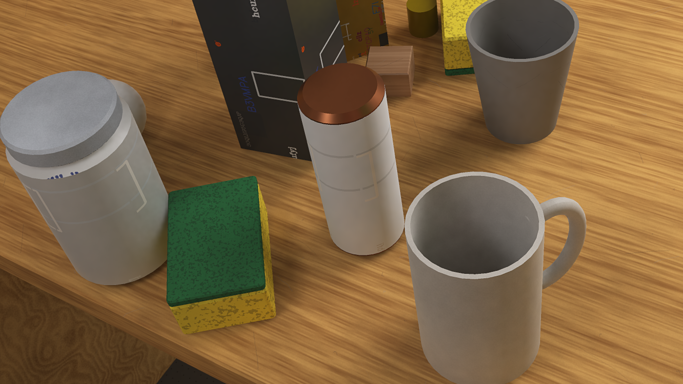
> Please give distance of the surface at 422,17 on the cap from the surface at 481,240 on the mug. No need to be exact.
27 cm
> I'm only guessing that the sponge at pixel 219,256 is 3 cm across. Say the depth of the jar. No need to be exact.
53 cm
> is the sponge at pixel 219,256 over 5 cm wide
yes
